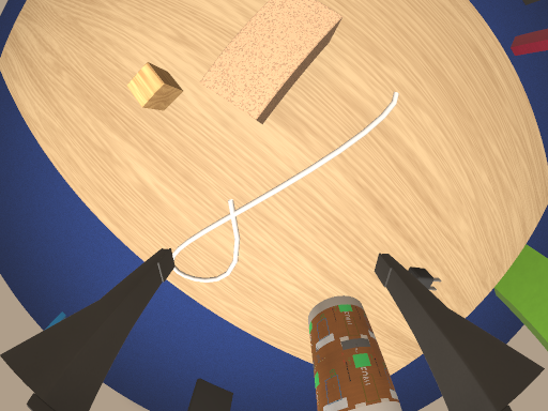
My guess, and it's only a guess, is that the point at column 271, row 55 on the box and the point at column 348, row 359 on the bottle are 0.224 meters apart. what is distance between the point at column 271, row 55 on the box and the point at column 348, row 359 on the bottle Roughly 0.235 meters in a straight line.
